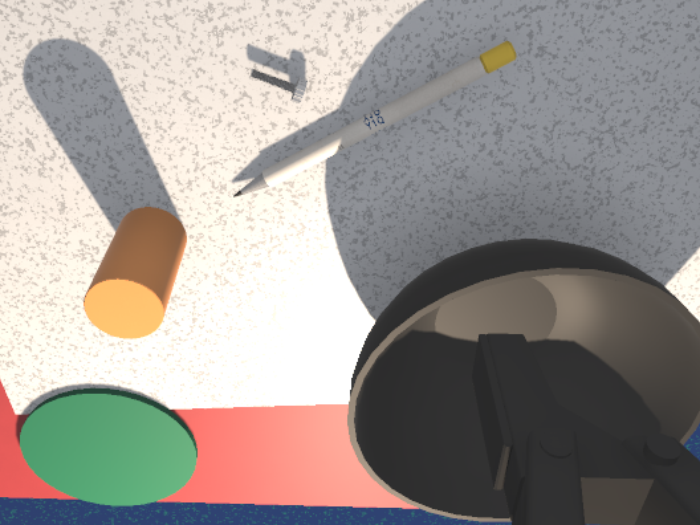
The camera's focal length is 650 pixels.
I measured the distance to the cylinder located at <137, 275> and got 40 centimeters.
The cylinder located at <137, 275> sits 40 centimeters from the camera.
